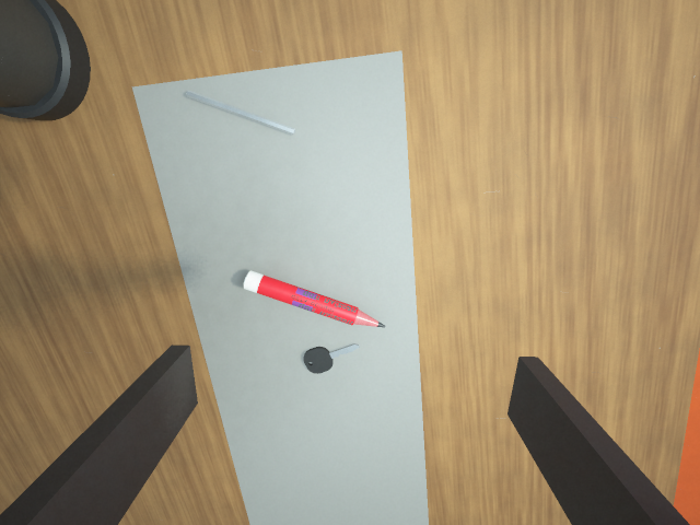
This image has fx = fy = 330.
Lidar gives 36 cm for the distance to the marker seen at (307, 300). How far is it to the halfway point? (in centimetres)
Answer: 18 cm
